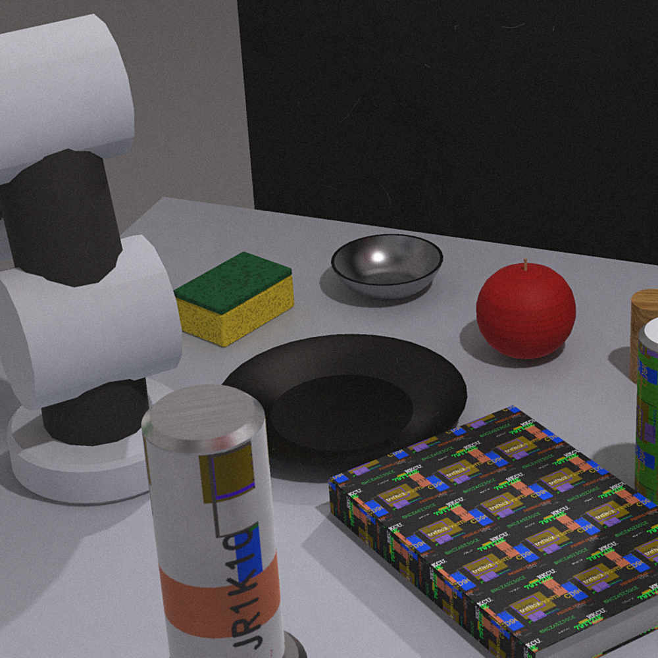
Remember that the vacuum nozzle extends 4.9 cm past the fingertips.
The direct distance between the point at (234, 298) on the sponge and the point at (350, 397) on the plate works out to 15 cm.
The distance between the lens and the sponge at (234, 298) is 160 cm.
